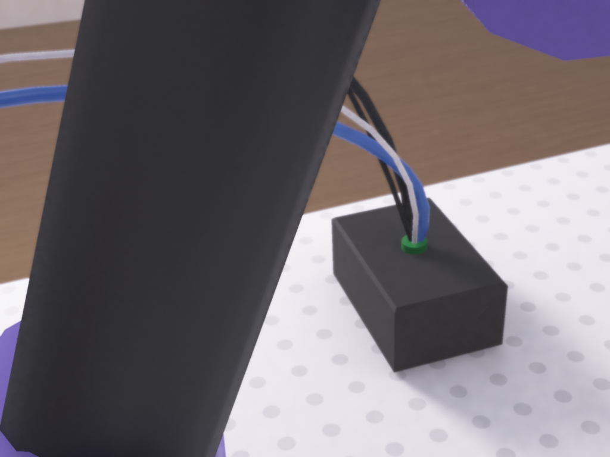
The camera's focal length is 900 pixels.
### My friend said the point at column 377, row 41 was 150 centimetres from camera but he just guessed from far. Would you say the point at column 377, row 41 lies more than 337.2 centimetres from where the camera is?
nope

